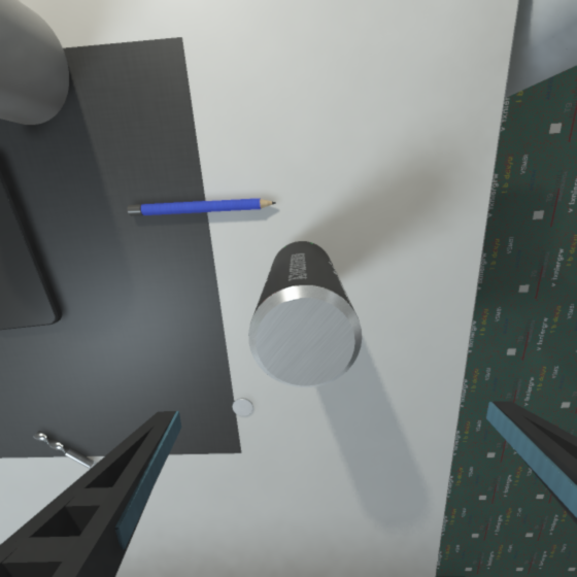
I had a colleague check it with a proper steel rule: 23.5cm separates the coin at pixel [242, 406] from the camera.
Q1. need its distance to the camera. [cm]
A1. 23.5cm

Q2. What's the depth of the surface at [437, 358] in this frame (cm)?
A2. approximately 21.8cm

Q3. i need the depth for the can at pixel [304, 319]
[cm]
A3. approximately 9.9cm

